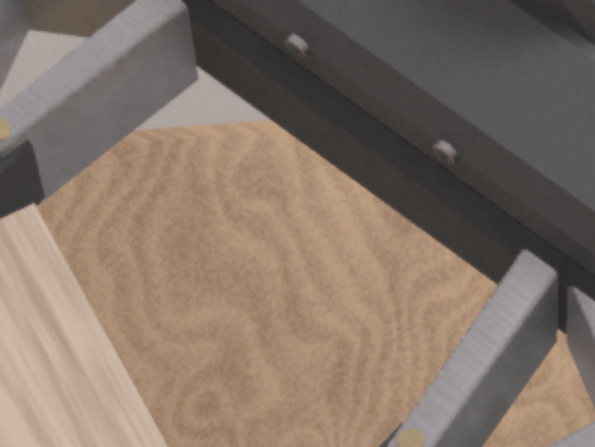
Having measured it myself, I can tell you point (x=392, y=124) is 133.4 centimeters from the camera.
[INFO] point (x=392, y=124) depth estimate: 133.4 centimeters
